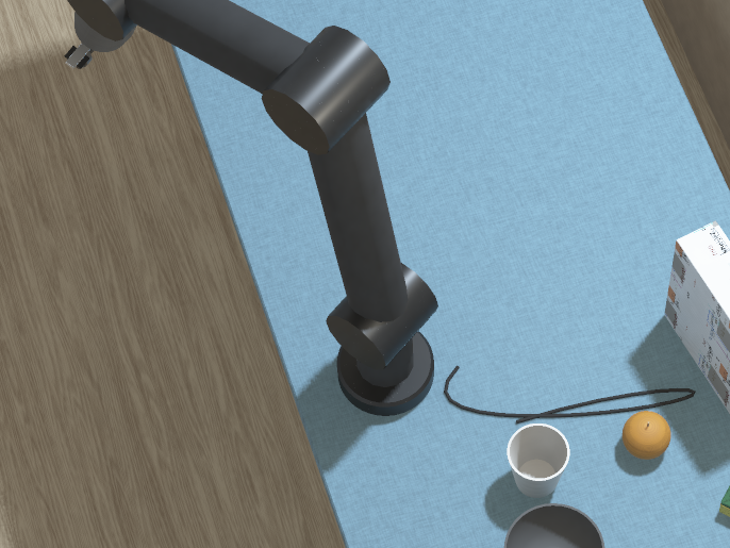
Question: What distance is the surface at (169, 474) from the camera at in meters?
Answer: About 4.03m.

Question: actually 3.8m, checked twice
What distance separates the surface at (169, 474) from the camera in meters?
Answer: 3.8m.

